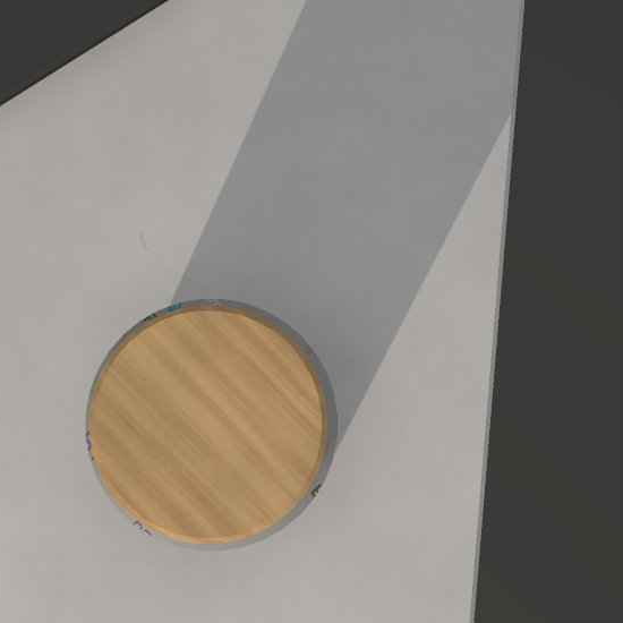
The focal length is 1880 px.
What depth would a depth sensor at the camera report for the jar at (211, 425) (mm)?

640 millimeters

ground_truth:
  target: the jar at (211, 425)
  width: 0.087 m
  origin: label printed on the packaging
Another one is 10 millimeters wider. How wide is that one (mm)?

97 millimeters

